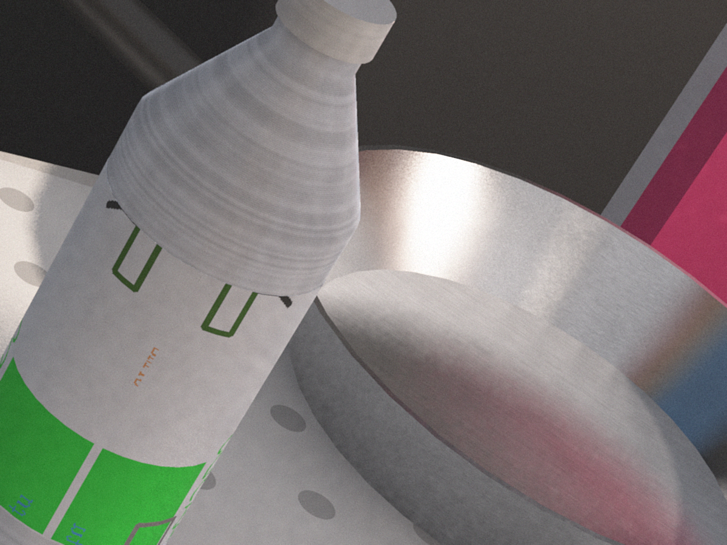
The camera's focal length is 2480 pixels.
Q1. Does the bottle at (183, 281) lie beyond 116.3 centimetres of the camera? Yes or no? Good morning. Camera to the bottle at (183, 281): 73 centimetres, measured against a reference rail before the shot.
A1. No

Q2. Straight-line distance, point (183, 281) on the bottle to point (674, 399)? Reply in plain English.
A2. It comes to 40.5 centimetres.

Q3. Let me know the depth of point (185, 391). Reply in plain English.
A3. It's 75 centimetres away.

